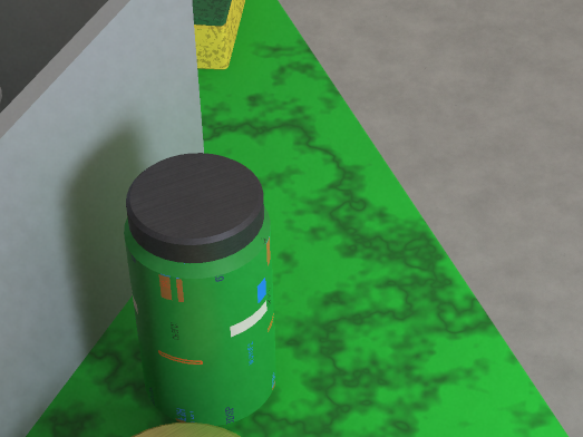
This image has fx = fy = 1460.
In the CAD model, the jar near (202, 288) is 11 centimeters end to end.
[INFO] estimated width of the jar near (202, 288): 5.3 centimeters
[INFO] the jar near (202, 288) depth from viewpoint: 53.4 centimeters
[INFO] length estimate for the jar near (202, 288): 11 centimeters
